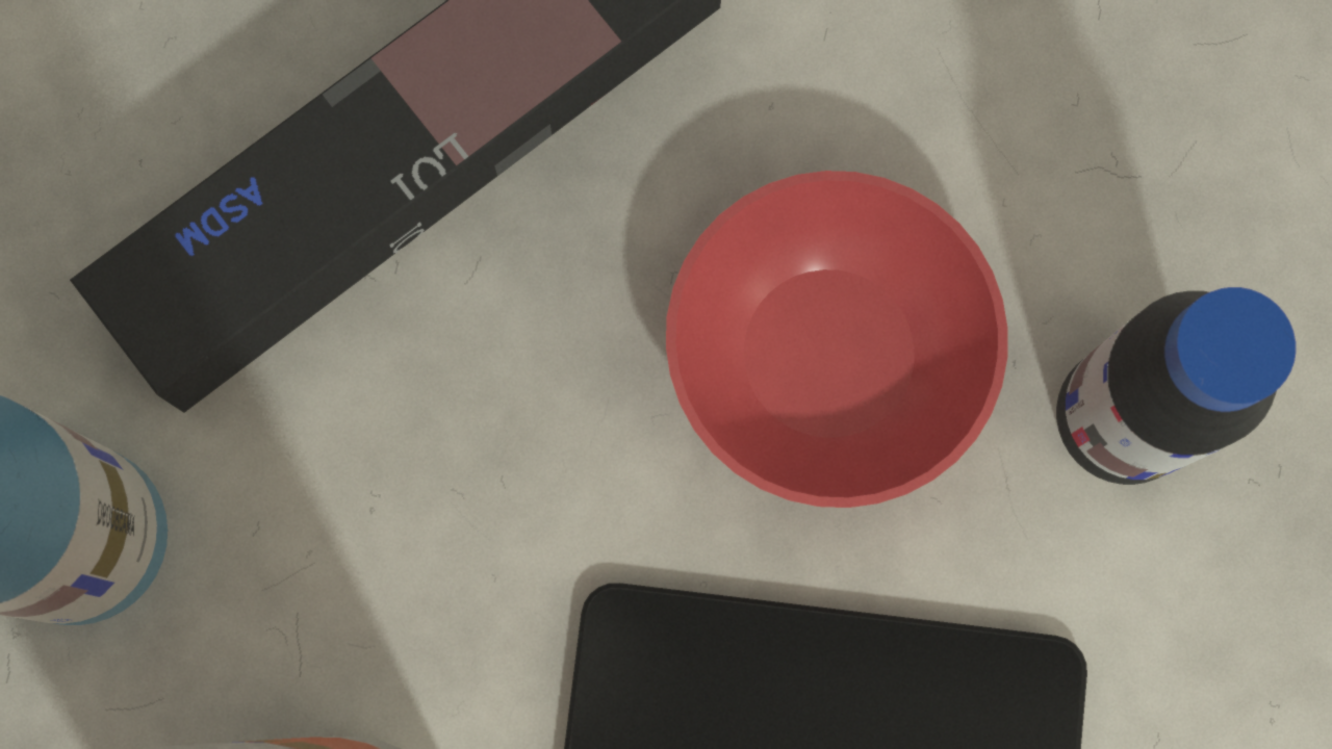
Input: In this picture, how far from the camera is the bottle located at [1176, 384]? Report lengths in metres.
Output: 0.537 metres
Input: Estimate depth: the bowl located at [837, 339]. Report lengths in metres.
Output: 0.647 metres
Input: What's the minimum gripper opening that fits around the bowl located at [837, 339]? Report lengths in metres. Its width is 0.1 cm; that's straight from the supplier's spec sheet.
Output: 0.1 cm can't be right. It looks like about 0.101 metres.
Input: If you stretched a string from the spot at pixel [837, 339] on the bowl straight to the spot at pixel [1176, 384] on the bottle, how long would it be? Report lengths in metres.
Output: 0.136 metres
